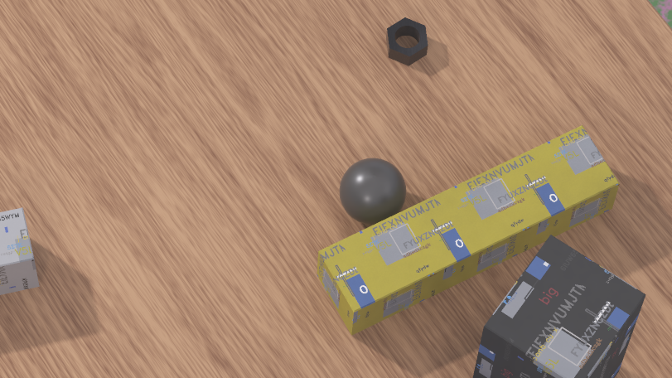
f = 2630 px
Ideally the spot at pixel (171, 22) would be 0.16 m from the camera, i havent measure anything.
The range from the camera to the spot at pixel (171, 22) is 1.76 m.
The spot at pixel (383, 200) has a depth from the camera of 1.66 m.
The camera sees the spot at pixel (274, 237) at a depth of 1.69 m.
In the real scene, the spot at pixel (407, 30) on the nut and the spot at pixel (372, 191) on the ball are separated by 0.14 m, point to point.
